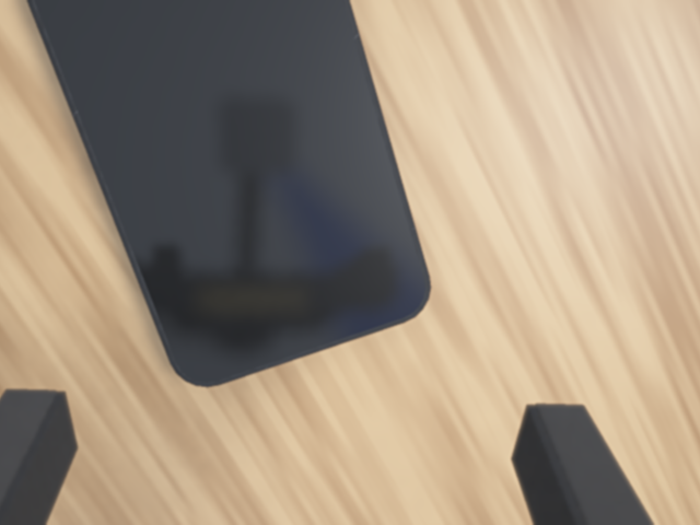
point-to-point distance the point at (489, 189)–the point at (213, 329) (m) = 0.079
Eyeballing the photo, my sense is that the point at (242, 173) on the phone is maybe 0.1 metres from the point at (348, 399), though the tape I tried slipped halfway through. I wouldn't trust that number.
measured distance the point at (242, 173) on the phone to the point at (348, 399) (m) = 0.068
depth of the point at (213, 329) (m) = 0.154
